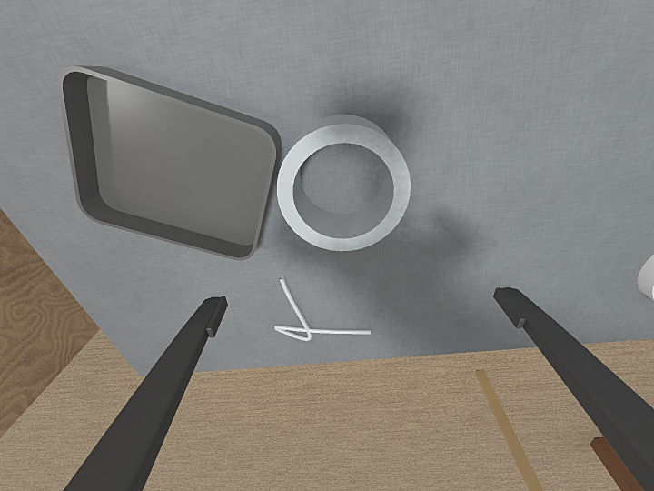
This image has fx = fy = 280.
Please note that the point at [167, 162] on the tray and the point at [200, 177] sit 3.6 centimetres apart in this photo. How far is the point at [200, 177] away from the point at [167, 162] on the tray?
3.6 centimetres
